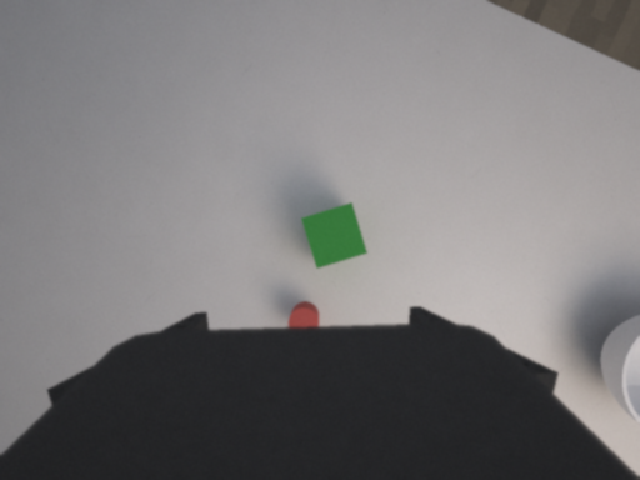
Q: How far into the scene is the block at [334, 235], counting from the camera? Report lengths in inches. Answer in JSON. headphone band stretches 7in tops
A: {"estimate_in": 8.8}
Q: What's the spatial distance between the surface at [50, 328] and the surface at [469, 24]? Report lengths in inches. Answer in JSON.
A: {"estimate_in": 17.9}
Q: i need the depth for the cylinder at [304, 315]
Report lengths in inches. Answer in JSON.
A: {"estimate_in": 9.6}
